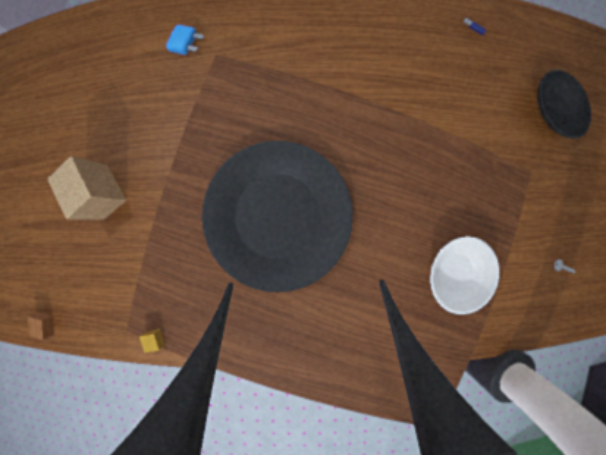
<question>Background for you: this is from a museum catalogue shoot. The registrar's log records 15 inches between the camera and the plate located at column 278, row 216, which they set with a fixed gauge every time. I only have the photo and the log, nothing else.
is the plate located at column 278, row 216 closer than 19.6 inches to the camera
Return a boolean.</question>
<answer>True</answer>
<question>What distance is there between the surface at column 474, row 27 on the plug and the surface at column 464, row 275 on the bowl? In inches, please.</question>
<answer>12.4</answer>
